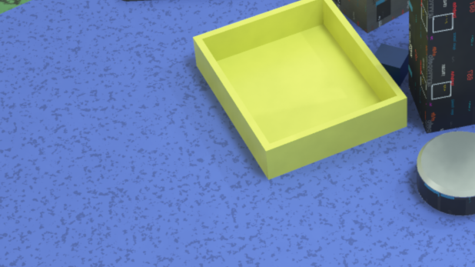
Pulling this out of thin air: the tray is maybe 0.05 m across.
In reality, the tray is 0.16 m wide.
